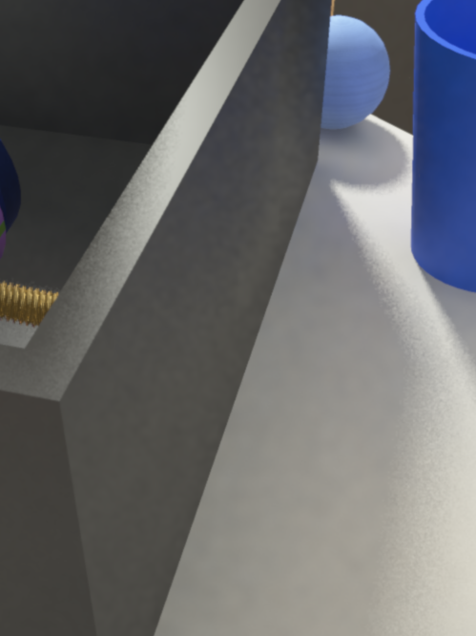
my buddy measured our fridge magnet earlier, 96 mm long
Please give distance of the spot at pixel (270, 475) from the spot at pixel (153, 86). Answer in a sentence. It's about 219 mm.
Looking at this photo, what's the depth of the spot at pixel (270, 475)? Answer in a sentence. It's about 285 mm away.
